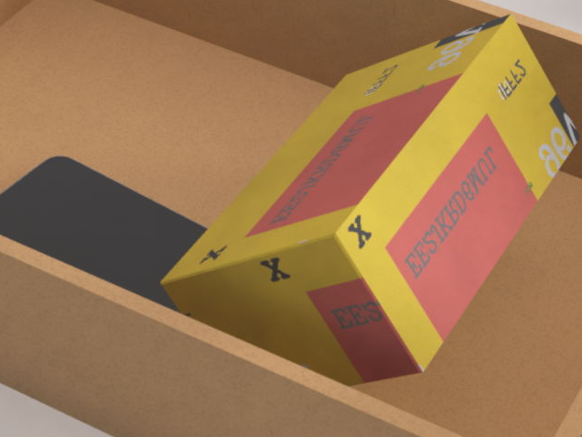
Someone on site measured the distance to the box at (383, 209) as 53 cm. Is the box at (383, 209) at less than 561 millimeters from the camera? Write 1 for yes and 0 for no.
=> 1
